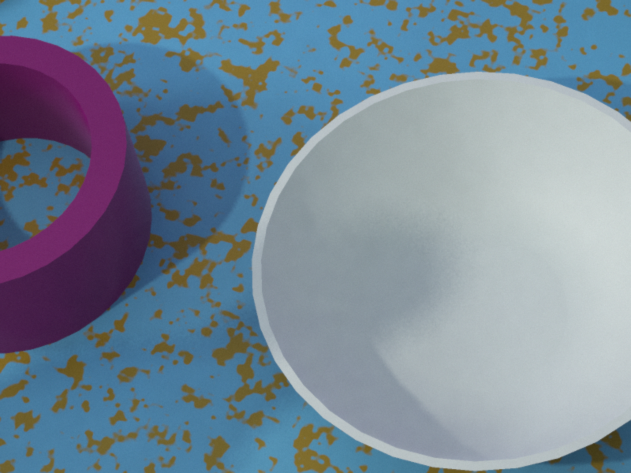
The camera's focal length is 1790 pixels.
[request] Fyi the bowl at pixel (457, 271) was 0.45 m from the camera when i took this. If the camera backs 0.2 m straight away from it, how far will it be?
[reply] 0.65 m
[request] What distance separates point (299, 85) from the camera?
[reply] 0.486 m
